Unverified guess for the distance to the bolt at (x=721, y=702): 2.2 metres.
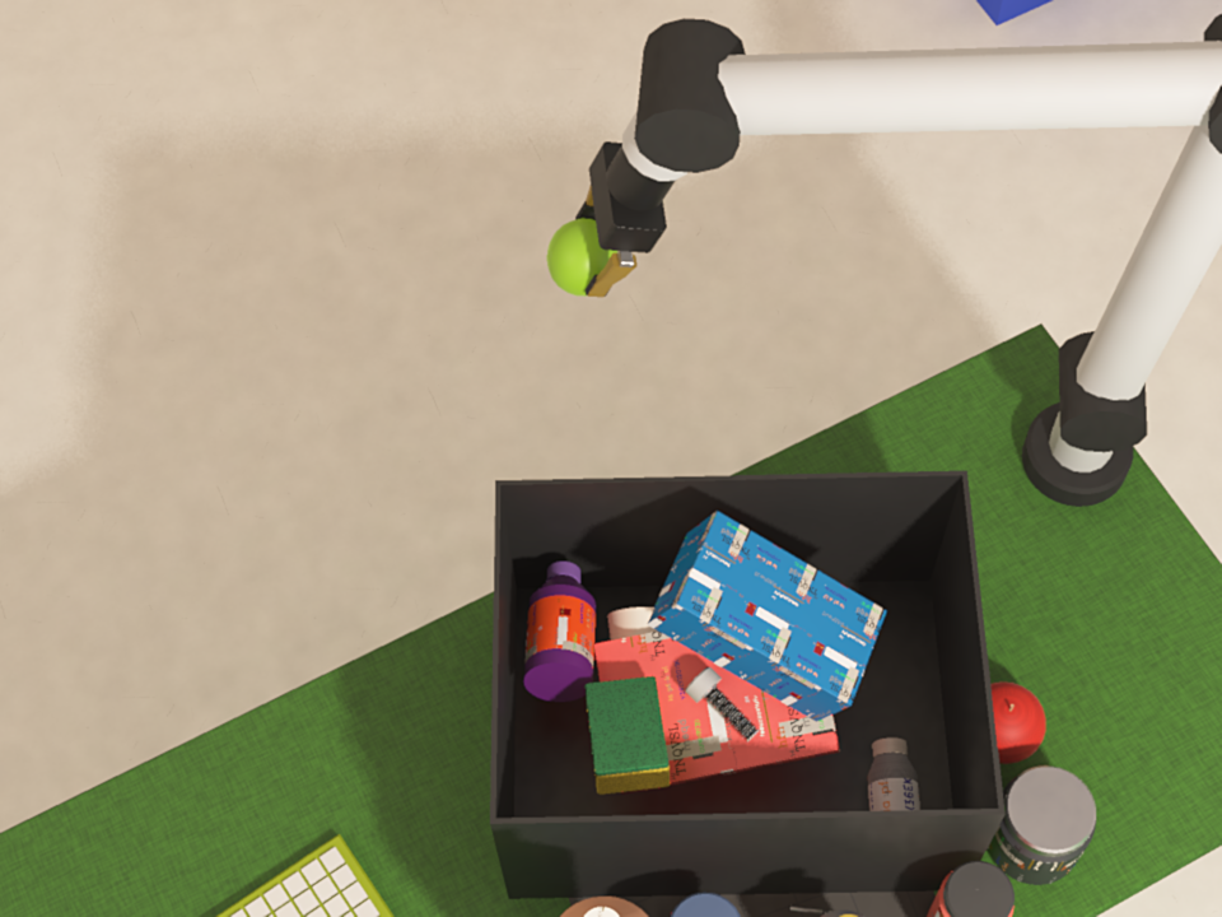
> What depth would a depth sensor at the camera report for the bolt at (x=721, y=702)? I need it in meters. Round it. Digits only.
1.7
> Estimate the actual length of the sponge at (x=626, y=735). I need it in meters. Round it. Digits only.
0.1
